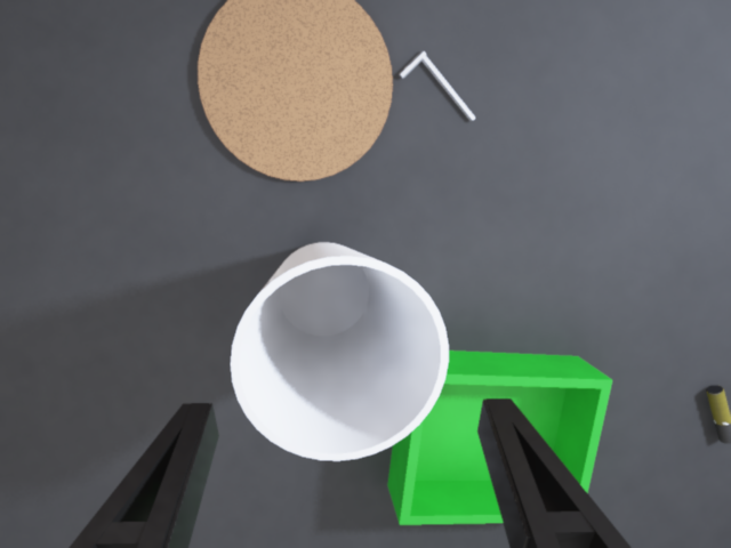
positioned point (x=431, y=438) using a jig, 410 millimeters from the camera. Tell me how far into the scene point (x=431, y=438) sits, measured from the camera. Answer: 410 millimeters
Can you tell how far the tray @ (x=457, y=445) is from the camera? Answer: 415 millimeters
